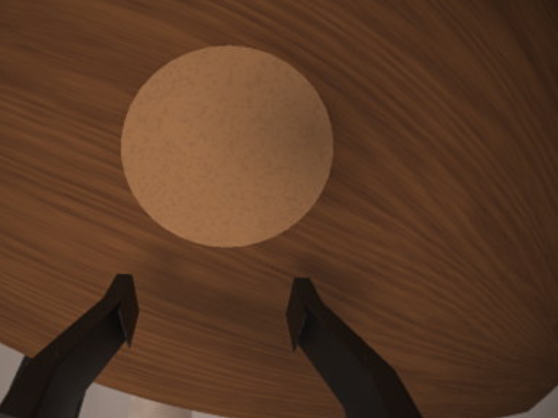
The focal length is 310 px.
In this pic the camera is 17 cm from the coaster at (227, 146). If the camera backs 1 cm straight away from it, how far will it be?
18 cm
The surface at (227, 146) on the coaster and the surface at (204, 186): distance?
3 cm
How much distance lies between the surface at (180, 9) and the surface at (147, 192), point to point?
11 cm
